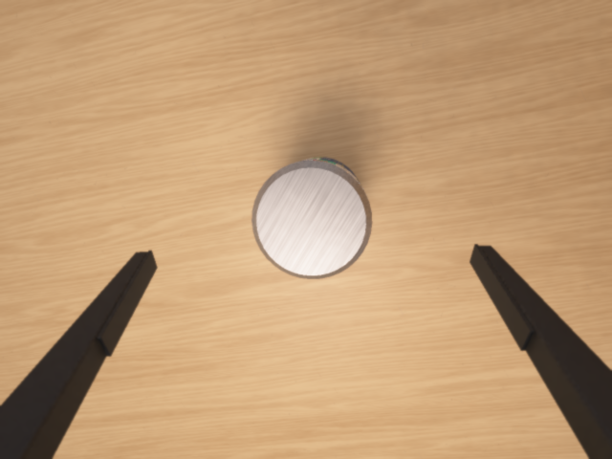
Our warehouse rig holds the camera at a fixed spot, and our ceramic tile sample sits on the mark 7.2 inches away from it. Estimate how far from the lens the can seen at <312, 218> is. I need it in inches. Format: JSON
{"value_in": 8.6}
